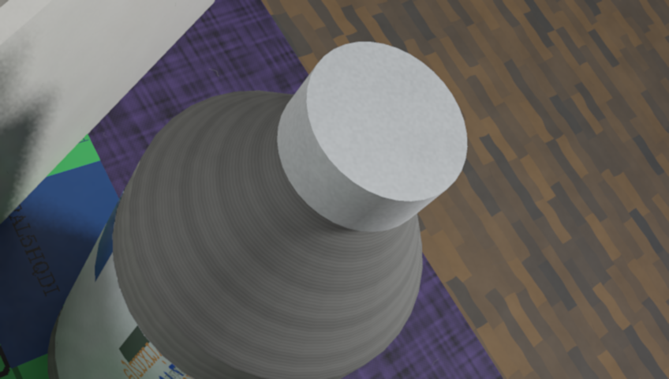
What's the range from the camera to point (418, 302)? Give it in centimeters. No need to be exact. about 32 centimeters
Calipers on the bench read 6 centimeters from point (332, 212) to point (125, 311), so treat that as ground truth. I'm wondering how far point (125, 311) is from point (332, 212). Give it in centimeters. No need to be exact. 6 centimeters
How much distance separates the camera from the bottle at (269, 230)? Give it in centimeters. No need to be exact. about 16 centimeters
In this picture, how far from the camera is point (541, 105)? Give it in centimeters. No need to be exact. about 136 centimeters
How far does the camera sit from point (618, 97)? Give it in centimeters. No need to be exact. about 144 centimeters
